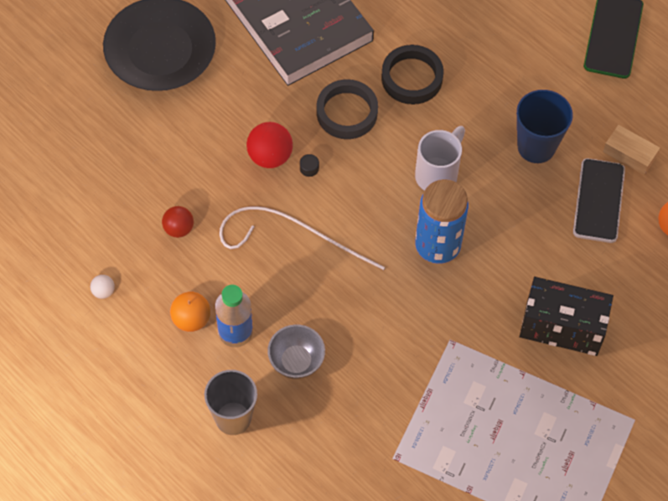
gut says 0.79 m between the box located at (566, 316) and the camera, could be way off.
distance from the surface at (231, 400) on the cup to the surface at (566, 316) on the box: 0.51 m.
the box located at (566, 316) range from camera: 2.43 m.
